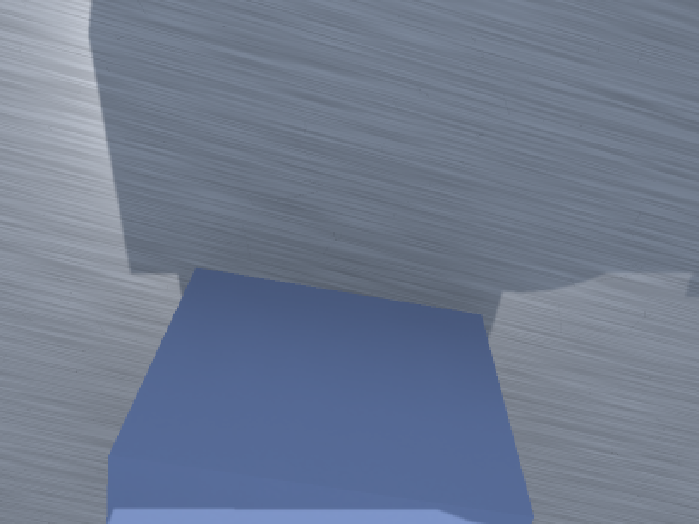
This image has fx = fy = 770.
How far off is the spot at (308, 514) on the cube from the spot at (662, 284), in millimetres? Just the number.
84
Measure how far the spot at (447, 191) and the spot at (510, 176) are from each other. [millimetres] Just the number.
11
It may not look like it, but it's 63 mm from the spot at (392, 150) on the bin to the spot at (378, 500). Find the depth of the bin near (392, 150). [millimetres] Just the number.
136
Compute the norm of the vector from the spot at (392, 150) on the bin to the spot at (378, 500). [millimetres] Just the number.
63
